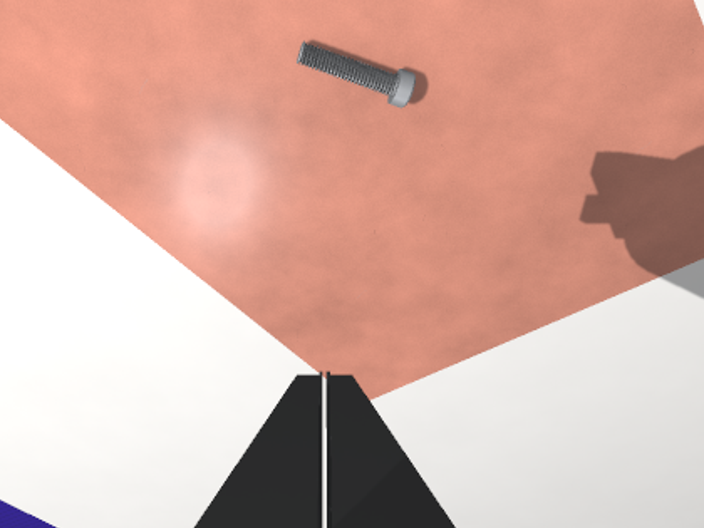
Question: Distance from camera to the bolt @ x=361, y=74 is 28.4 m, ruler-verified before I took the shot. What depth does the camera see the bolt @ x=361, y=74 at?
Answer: That 28.4 m doesn't fit this picture. I'd estimate 28.4 cm.

